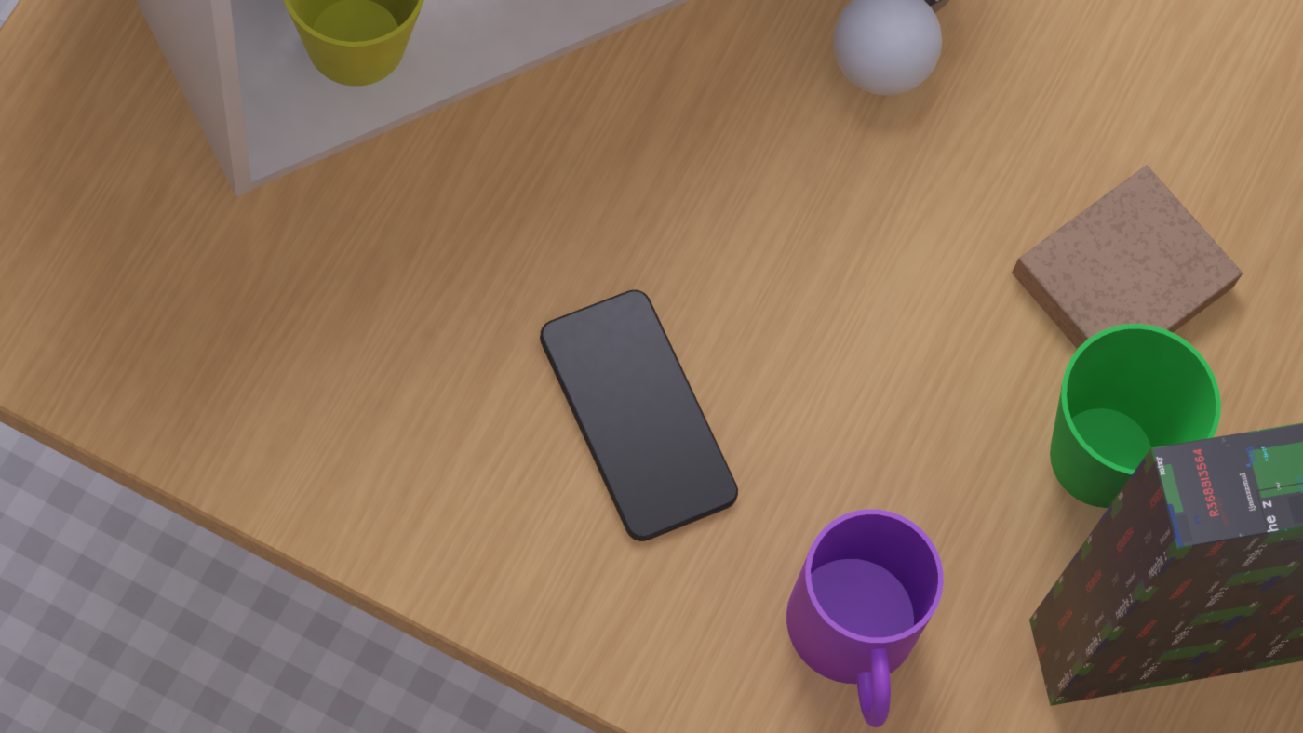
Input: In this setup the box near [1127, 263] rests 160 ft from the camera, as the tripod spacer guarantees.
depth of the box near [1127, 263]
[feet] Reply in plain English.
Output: About 6.1 ft, going by the photo. Is 160 ft a typo?
